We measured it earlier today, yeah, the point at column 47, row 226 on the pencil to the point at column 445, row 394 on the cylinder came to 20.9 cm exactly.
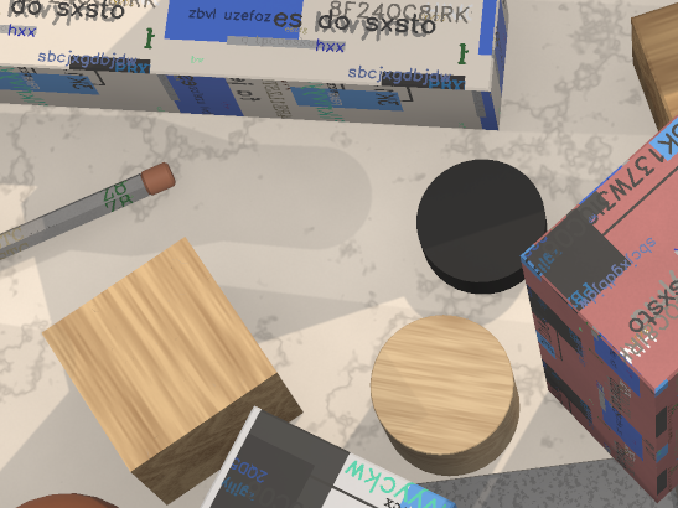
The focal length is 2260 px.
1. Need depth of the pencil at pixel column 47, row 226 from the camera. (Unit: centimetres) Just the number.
103.5
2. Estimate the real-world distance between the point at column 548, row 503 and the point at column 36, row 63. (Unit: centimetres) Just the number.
30
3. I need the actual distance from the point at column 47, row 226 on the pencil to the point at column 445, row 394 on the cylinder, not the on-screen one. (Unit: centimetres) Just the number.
20.9
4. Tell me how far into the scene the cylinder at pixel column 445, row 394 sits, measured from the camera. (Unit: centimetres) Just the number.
95.2
